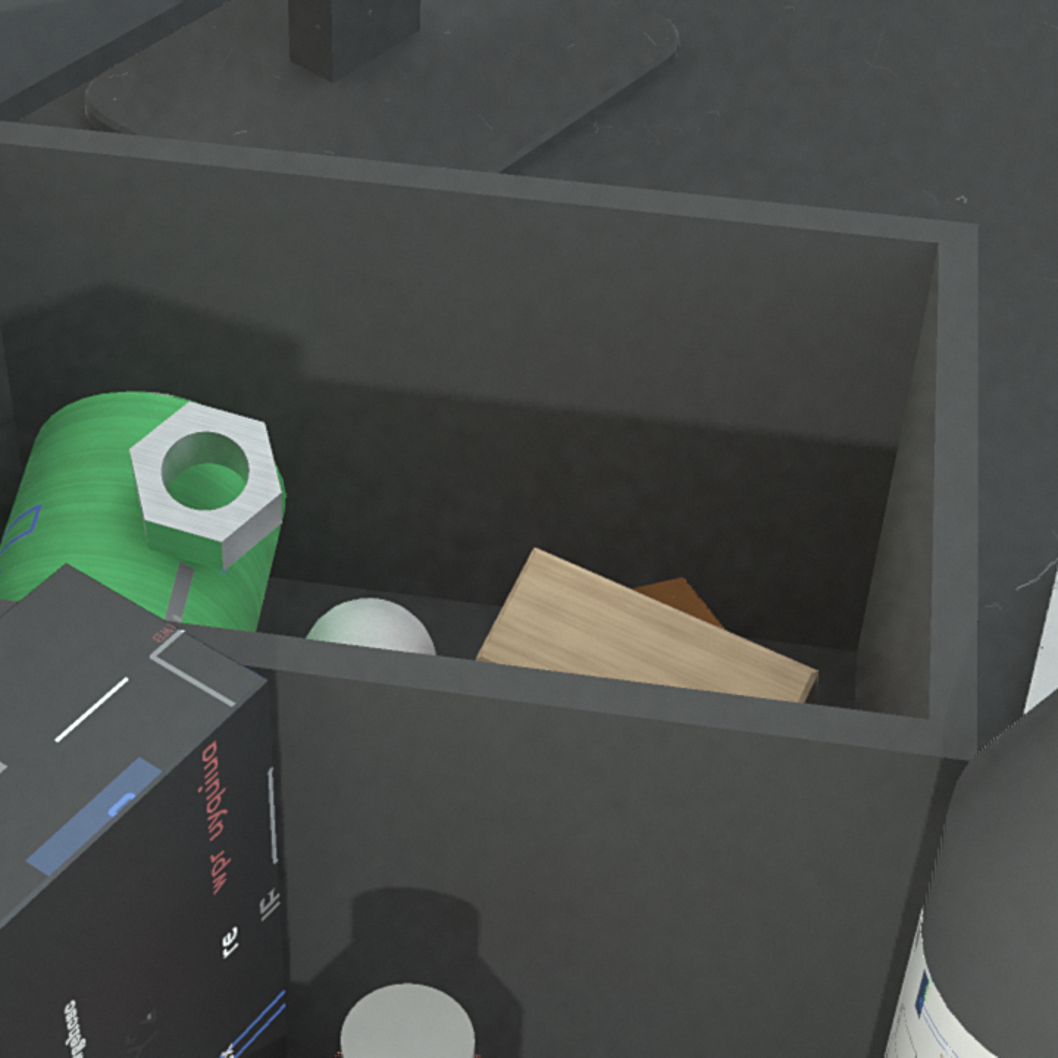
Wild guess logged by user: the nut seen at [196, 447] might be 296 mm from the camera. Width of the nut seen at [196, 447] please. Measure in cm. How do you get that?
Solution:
Distance from the camera ≈ 66.8 cm
Endpoints: (138, 501), (274, 471)
Size in the image = √((274 - 138)² + (501 - 471)²) = 139 px
Focal length ≈ 2410 px
Physical size = distance from the camera · size in the image / focal length = 66.8 · 139 / 2410 = 3.9 cm
